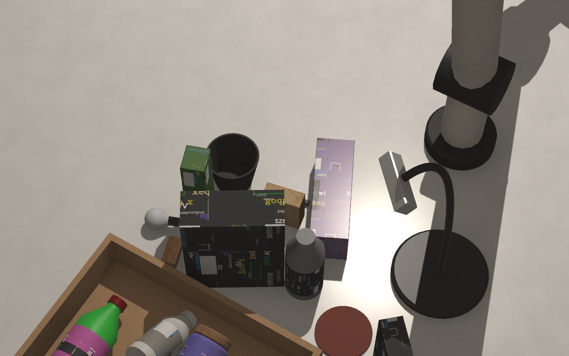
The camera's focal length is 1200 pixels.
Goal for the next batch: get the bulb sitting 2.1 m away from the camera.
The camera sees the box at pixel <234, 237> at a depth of 1.83 m.
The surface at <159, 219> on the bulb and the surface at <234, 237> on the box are 0.22 m apart.
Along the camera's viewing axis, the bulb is 2 m out.
